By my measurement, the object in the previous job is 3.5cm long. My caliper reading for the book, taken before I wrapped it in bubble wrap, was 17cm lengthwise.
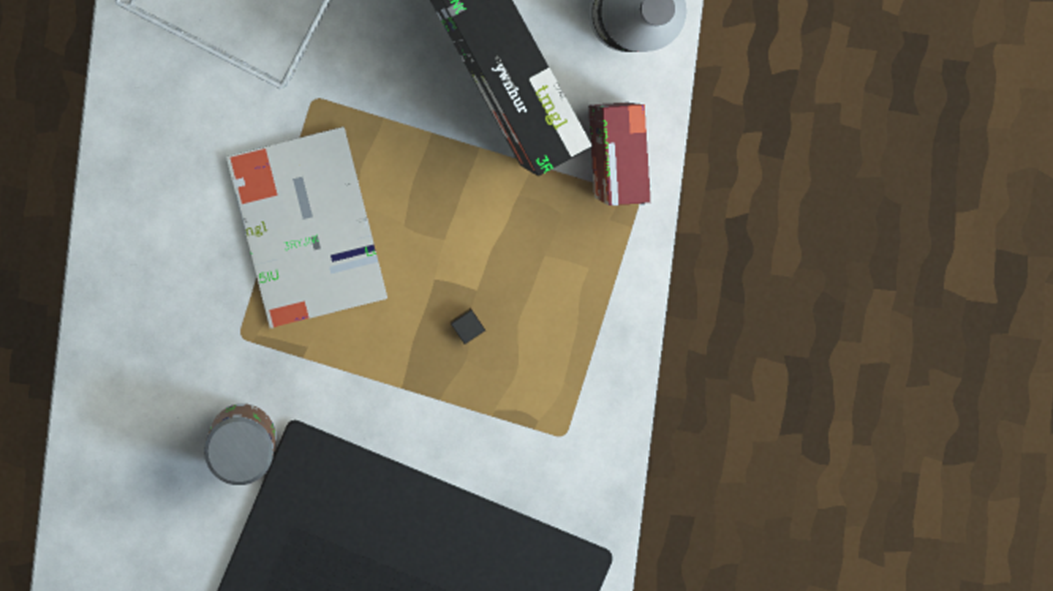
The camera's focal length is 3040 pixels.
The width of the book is 12cm.
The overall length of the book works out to 17cm.
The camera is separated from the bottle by 271cm.
